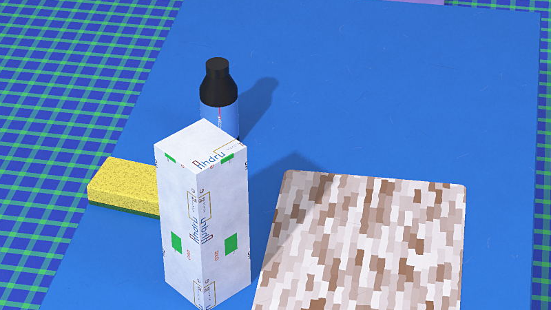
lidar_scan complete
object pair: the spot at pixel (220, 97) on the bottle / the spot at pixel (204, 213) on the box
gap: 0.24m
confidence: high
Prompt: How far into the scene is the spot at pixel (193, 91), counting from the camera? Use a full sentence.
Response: The range from the camera to the spot at pixel (193, 91) is 1.46m.

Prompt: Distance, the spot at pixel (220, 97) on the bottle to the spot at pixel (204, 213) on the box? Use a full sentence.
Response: The straight-line distance between the spot at pixel (220, 97) on the bottle and the spot at pixel (204, 213) on the box is 0.24m.

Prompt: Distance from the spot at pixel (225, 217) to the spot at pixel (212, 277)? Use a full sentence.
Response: The segment joining the spot at pixel (212, 277) and the spot at pixel (225, 217) has a length of 0.06m.

